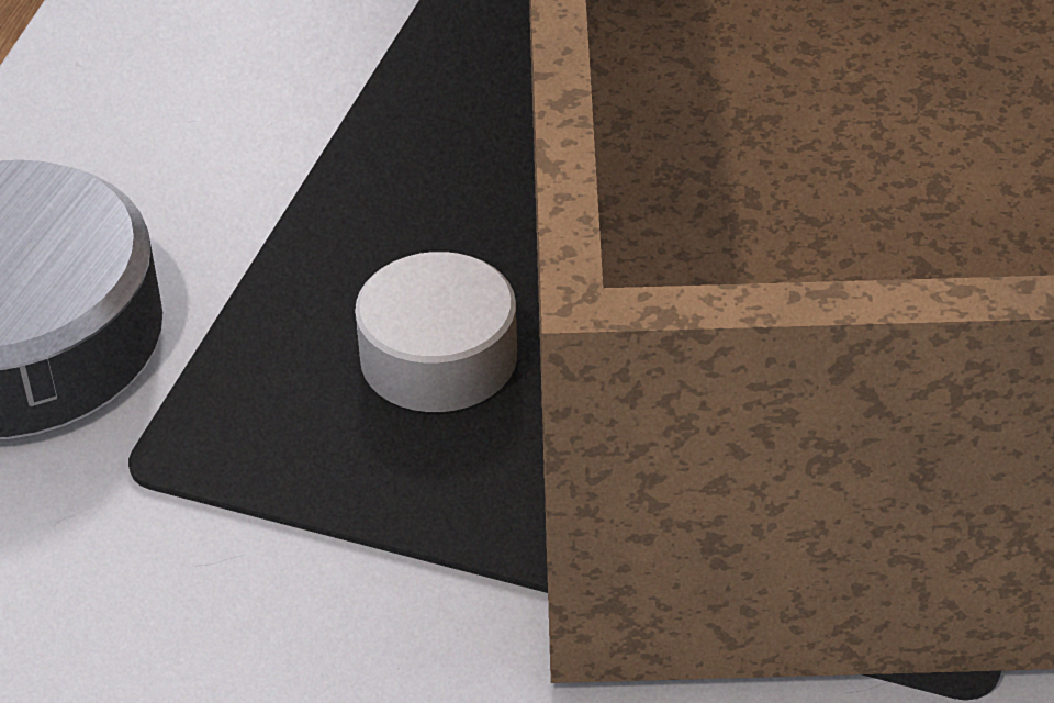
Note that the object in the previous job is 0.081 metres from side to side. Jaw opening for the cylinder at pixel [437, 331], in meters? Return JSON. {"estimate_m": 0.043}
